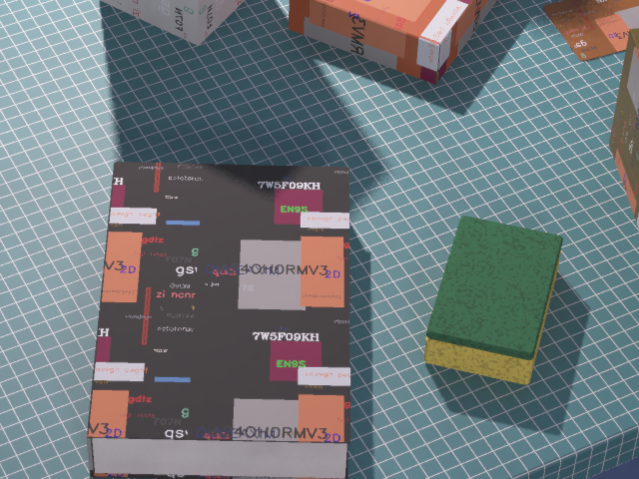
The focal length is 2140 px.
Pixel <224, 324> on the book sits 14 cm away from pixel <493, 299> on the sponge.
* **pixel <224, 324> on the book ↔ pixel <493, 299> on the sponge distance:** 14 cm
